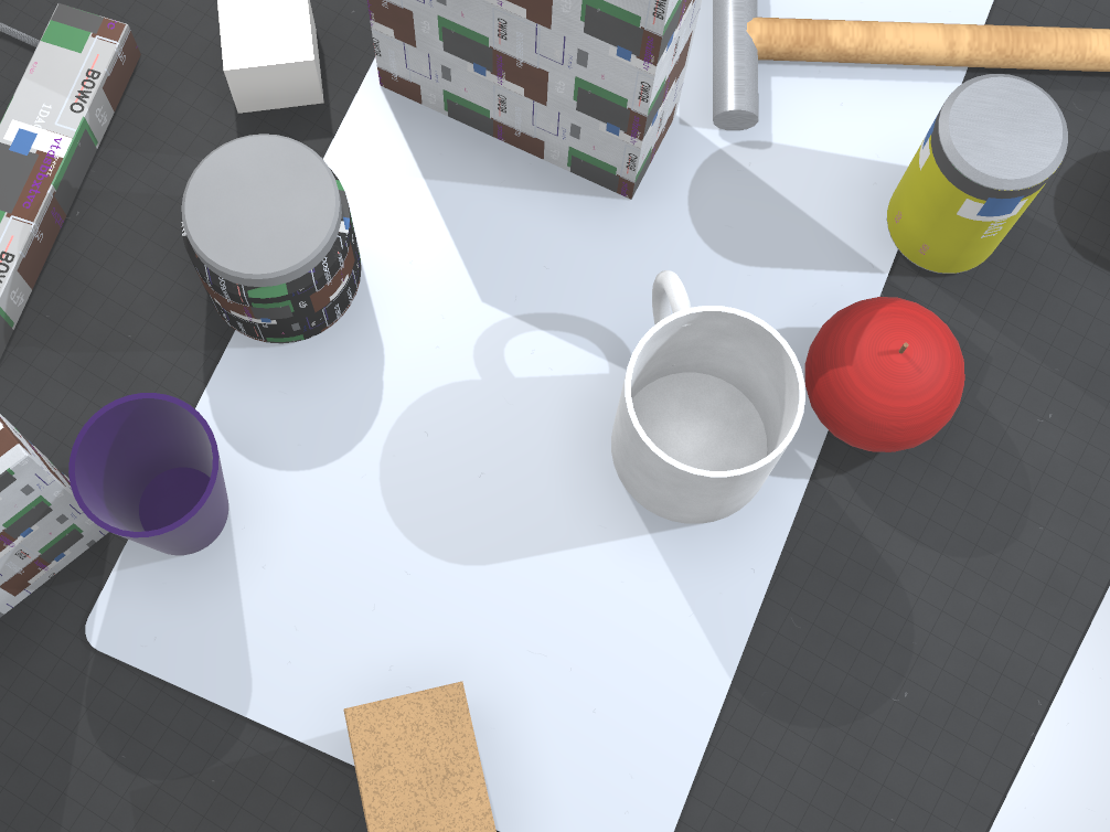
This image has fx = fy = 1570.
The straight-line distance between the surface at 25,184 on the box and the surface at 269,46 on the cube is 0.159 metres.
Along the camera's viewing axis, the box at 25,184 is 0.892 metres out.
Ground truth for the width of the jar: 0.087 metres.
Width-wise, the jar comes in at 0.087 metres.
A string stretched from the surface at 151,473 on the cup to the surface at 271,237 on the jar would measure 0.154 metres.
